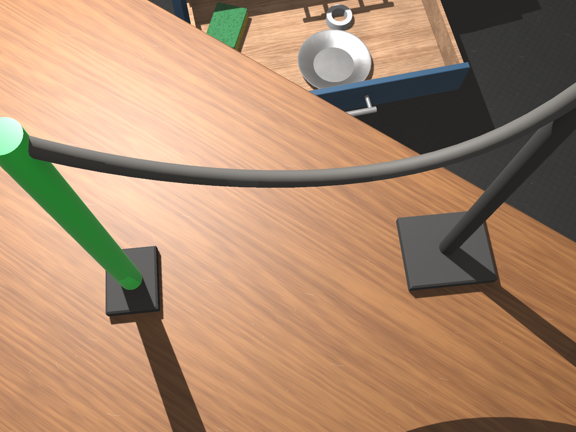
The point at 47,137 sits 26.9 inches from the camera.
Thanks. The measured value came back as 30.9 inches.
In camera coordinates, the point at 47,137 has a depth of 30.9 inches.
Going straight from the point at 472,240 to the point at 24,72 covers 24.7 inches.
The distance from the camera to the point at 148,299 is 27.5 inches.
